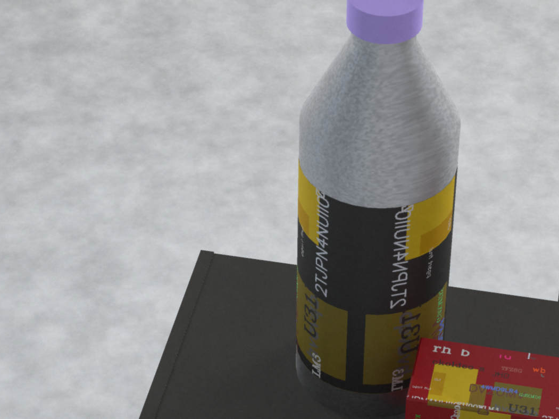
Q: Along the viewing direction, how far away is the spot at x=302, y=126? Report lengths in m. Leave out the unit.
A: 0.826
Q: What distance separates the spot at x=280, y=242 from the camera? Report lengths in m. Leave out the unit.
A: 3.089
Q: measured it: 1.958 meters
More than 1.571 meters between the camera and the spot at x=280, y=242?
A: yes
